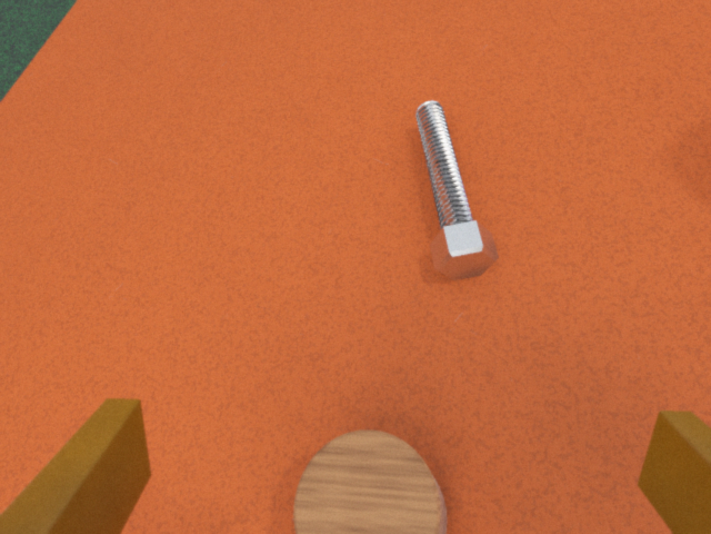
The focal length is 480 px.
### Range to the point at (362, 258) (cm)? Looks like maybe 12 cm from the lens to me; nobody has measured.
24.2

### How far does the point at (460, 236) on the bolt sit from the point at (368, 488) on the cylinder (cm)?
11

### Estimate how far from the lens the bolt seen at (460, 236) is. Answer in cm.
20.7

